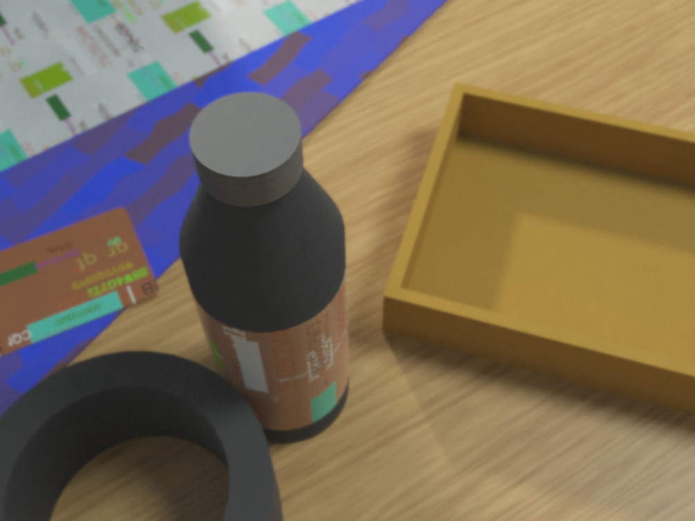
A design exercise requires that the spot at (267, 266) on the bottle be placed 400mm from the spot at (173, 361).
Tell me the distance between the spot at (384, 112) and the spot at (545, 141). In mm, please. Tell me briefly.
Around 83mm, point to point.
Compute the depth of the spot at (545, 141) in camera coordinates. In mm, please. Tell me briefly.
427mm from the camera.
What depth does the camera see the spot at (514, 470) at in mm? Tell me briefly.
About 347mm from the camera.
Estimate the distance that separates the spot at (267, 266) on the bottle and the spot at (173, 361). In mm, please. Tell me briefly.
Estimated: 87mm.
